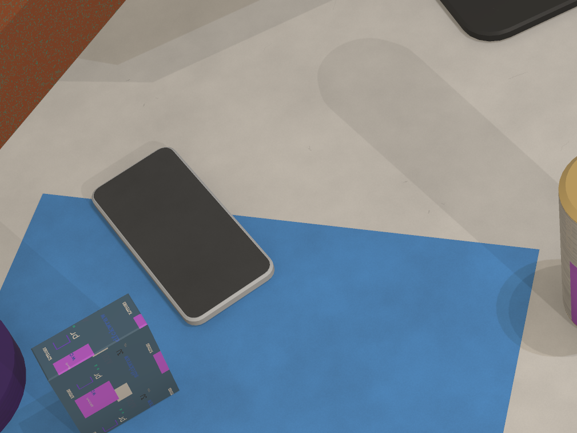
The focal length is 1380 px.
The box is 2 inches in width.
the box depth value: 25 inches.
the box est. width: 2 inches.
